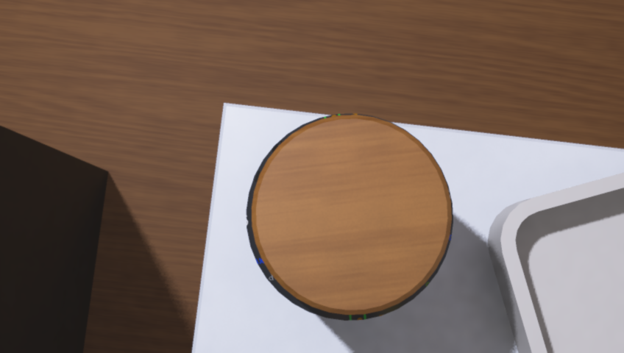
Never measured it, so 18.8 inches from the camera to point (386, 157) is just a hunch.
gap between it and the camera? It's about 14 inches away.
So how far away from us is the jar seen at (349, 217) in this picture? Roughly 13.9 inches from the viewpoint.
